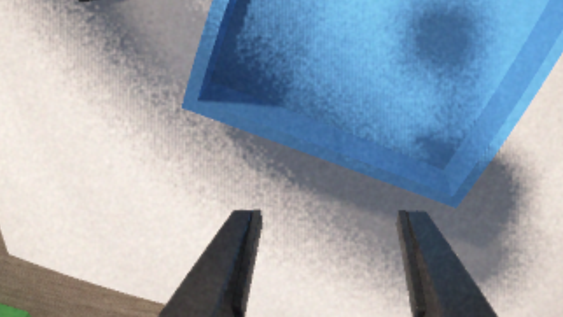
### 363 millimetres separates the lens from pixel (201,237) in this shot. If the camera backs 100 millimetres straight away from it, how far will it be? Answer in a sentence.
That comes to 463 millimetres.

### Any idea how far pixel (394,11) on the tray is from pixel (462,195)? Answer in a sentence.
It comes to 133 millimetres.

